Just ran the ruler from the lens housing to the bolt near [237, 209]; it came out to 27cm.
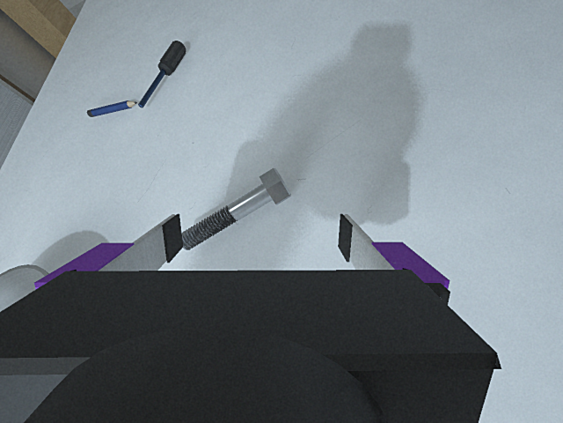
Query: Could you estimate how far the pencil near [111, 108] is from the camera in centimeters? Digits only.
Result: 49.8
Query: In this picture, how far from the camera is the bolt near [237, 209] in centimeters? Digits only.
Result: 27
